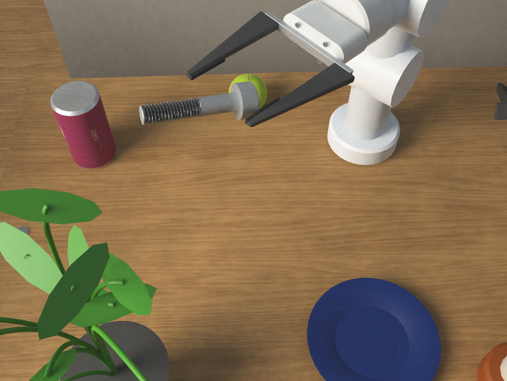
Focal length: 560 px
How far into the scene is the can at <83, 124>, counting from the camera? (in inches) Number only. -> 30.1
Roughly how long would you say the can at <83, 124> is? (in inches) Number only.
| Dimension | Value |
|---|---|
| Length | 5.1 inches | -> 5.1
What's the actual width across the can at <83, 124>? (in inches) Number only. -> 2.5
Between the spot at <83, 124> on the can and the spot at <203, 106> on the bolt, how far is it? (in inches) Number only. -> 14.4
